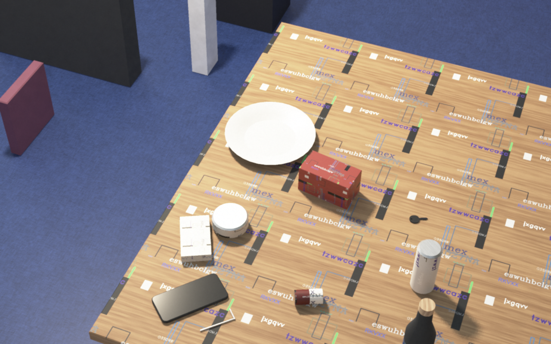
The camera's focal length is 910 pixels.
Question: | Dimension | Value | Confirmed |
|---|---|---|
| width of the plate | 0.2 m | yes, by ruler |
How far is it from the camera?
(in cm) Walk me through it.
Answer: Real span = 20.0 cm (given)
Edge pixels: (225, 133), (315, 133)
Span in the image = 315 - 225 = 90 px
Distance = focal length · real span / span in the image = 910 · 20.0 / 90 = 202.2 cm
